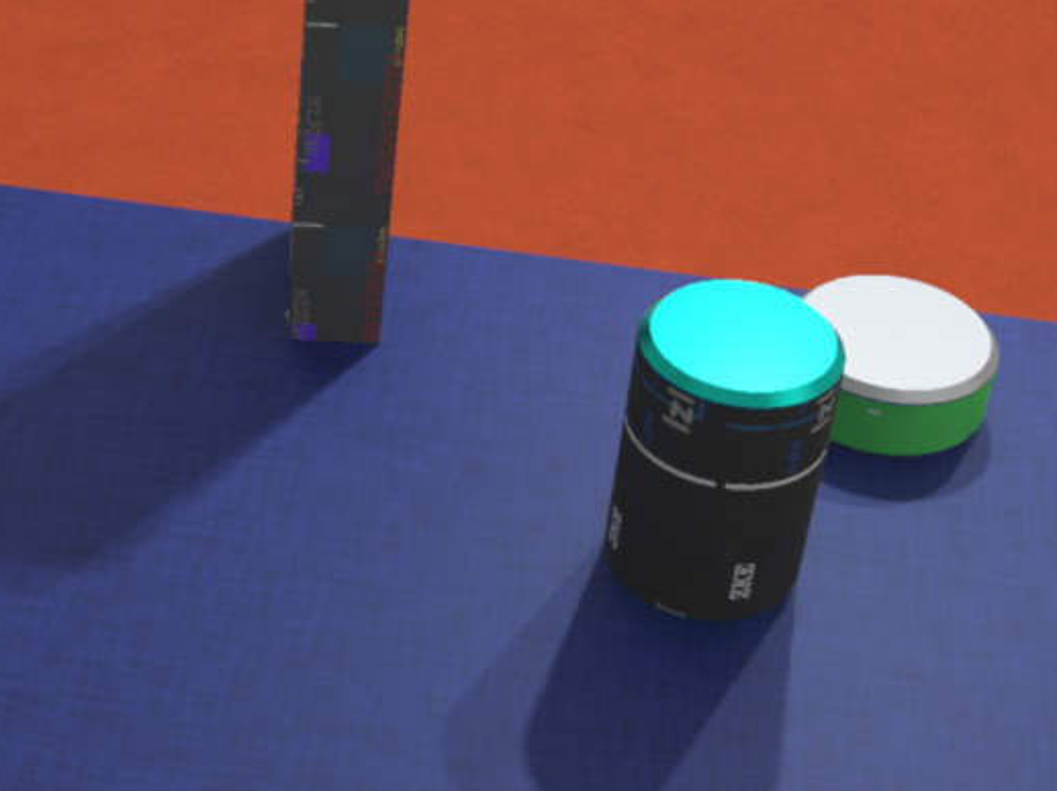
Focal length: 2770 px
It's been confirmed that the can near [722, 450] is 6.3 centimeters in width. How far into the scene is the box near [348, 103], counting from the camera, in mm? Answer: about 970 mm
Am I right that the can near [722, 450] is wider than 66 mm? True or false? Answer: false
